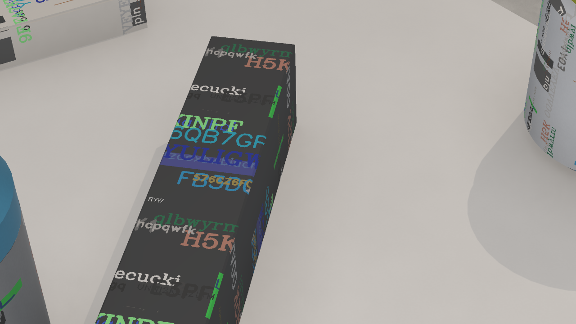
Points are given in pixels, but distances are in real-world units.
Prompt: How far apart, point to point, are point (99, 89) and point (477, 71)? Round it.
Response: ~19 cm

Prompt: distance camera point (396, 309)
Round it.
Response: ~44 cm

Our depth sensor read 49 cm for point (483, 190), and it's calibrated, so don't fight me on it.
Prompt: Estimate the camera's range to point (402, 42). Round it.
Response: ~57 cm

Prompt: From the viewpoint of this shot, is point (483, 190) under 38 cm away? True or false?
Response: False

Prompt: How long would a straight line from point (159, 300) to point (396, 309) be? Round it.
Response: ~10 cm

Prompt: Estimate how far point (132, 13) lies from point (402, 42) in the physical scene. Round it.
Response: ~14 cm

